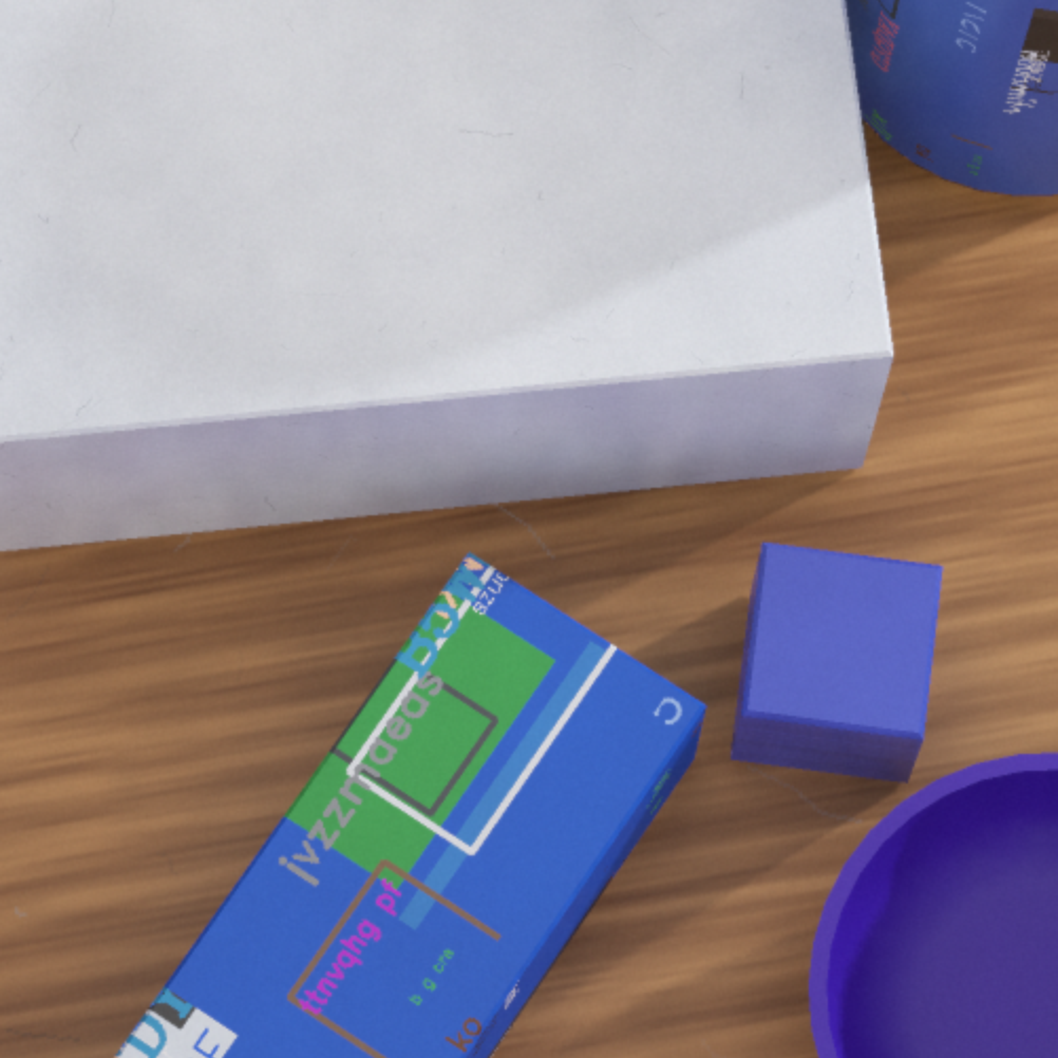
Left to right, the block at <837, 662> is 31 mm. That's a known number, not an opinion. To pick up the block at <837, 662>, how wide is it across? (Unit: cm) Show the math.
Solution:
True size ≈ 3.1 cm (from the question)
There's nothing to calculate: the width is 3.1 cm.
